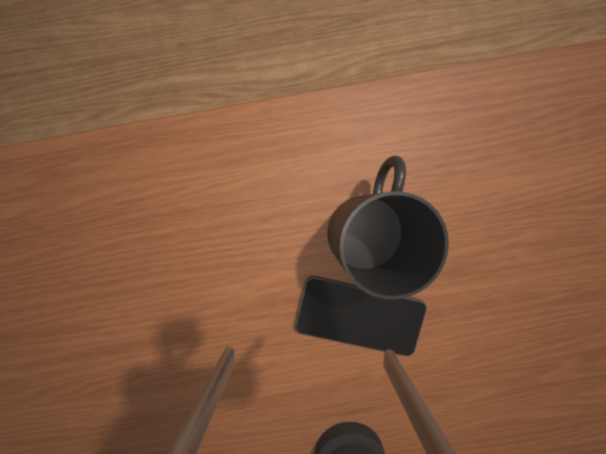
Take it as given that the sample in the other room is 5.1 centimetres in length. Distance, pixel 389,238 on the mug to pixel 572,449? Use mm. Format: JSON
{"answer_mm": 383}
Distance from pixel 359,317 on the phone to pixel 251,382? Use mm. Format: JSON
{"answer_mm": 160}
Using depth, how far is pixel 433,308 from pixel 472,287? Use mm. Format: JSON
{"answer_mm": 55}
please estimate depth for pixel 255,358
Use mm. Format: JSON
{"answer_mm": 312}
